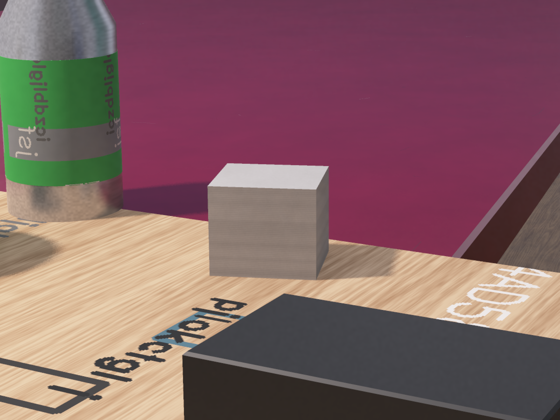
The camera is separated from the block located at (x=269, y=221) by 18.2 in.
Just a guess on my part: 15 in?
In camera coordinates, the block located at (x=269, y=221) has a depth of 18.2 in.
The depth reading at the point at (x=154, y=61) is 38 in.
